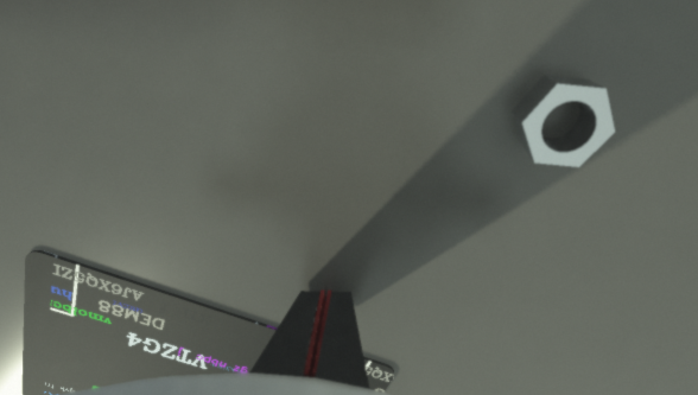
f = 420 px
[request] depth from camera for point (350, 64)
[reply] Point (350, 64) sits about 69 mm away.
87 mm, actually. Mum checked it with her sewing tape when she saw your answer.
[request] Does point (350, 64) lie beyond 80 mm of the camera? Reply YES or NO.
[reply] YES.
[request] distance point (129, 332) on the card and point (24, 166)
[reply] I get 54 mm.
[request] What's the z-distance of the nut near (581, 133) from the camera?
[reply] 84 mm.
